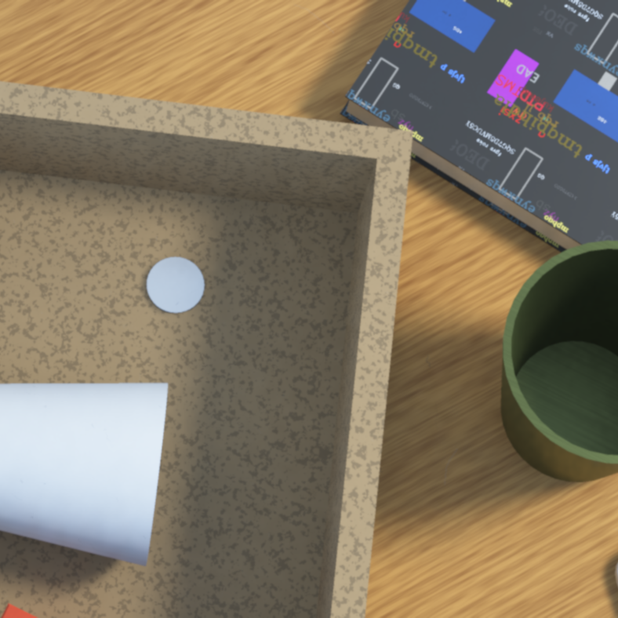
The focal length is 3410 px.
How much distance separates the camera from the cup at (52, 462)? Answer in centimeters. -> 121
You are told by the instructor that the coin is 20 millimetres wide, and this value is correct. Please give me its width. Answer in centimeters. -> 2
